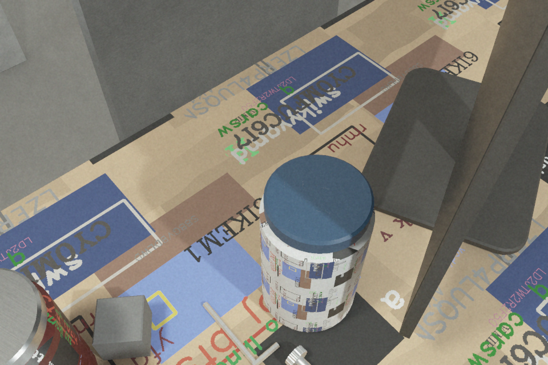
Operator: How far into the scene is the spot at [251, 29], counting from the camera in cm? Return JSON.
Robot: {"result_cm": 165.6}
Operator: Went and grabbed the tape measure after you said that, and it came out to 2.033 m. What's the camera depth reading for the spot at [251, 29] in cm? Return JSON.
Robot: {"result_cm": 203.3}
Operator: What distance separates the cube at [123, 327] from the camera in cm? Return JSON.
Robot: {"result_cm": 53.6}
